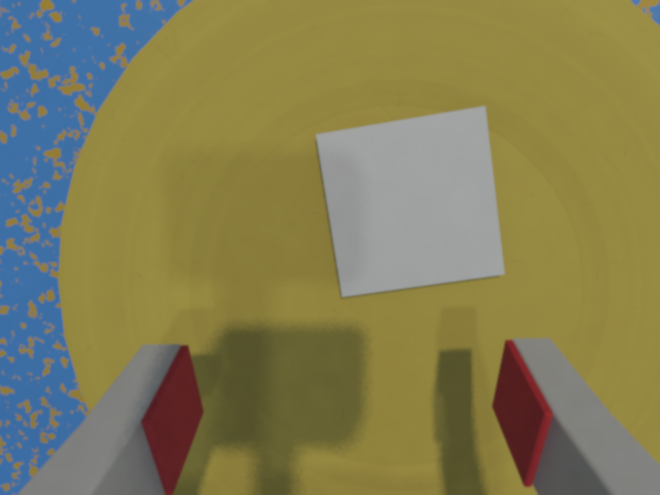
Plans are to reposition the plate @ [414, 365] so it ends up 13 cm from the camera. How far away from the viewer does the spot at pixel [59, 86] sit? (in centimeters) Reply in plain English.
It's 16.3 cm away.
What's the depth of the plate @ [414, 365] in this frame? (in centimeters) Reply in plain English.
The depth is 15.6 cm.
